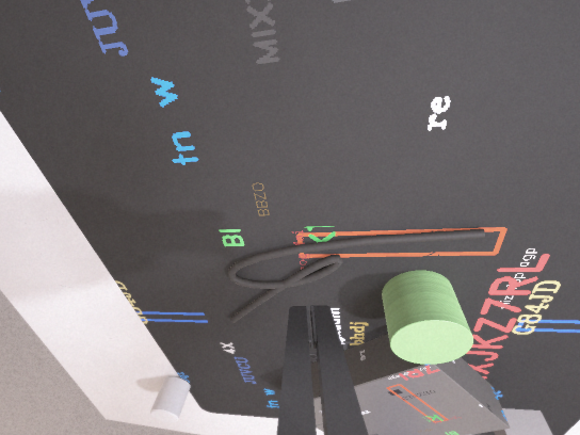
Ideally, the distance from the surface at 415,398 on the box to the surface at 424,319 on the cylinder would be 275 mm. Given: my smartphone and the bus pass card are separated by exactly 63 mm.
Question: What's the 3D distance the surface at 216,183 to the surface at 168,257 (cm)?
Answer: 8.5 cm

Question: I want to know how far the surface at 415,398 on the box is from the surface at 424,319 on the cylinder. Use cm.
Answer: 11.2 cm

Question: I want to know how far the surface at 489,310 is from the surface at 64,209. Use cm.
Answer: 33 cm

